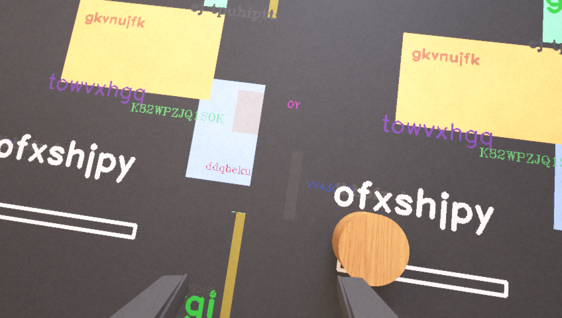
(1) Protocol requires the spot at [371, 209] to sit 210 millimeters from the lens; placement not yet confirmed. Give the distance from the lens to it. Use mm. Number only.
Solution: 247
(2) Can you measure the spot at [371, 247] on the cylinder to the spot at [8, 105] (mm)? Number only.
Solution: 357
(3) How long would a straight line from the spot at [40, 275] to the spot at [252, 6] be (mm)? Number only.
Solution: 315
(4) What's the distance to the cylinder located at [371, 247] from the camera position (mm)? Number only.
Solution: 211
